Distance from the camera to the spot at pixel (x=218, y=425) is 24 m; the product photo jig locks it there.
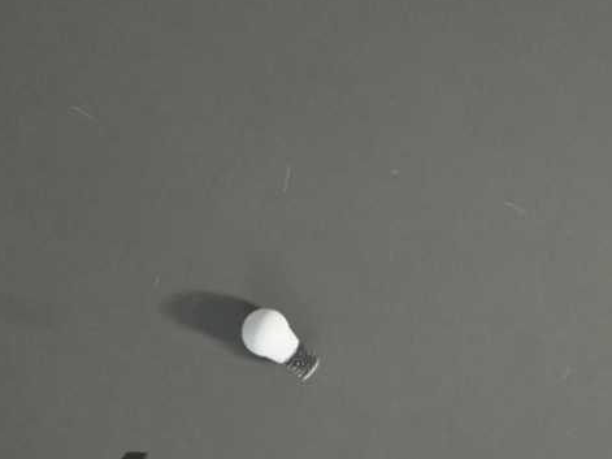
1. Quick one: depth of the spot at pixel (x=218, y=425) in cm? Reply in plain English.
About 24 cm, going by the photo. Is 24 m a typo?
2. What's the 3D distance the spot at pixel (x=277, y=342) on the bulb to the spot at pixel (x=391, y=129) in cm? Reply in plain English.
They're about 10 cm apart.
